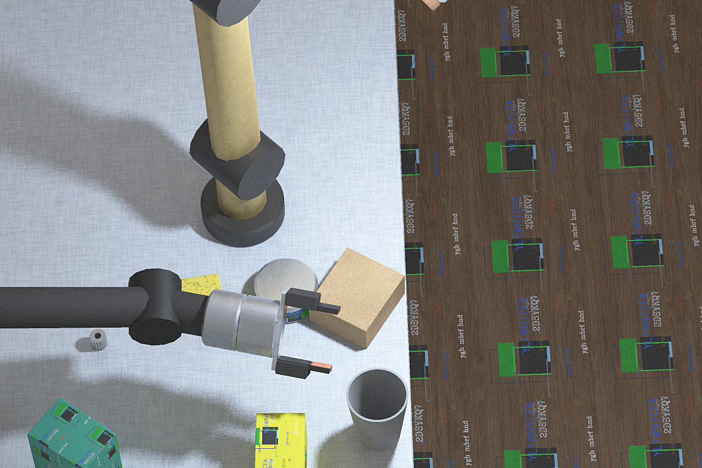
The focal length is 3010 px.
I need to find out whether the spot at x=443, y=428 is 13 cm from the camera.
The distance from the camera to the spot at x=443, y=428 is 480 cm.
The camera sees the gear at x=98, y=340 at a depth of 395 cm.
